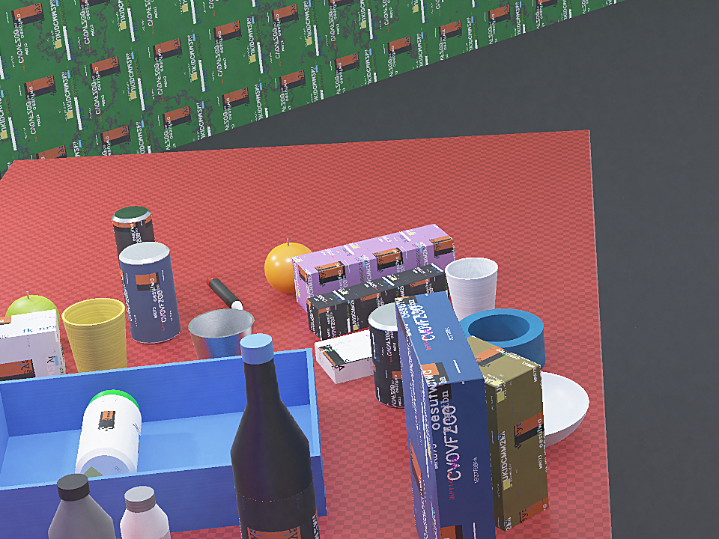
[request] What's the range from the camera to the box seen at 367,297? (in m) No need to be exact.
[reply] About 2.4 m
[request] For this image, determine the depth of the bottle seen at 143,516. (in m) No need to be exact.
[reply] About 1.9 m
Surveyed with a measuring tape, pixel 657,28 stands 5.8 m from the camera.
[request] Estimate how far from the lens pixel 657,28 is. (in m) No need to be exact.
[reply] 5.8 m
